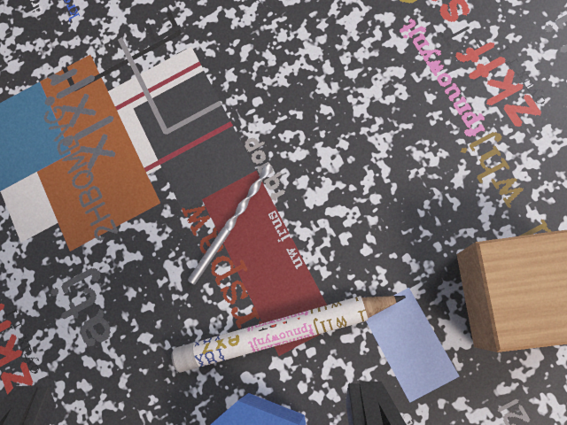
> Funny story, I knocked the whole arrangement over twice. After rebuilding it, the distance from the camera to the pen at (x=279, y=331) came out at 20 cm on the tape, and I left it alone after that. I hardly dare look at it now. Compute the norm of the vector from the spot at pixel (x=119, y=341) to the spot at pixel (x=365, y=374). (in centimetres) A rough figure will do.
approx. 10 cm
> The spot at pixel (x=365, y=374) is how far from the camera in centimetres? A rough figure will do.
approx. 20 cm
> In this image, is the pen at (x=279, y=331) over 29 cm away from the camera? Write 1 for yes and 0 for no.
0
